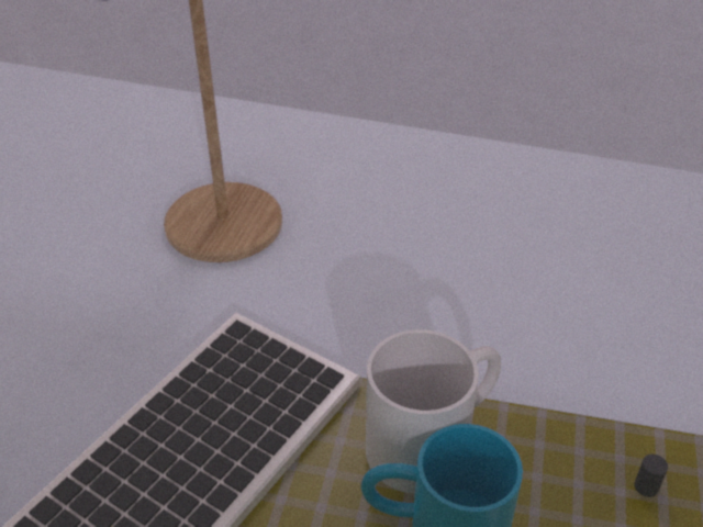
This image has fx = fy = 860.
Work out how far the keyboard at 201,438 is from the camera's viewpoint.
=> Close to 643 mm.
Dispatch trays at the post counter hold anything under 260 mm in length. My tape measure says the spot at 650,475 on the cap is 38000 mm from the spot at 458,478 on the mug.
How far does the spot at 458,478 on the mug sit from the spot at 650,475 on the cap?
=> Roughly 135 mm. The 38000 mm figure must have the wrong number or unit.
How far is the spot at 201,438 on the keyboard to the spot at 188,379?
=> Roughly 61 mm.
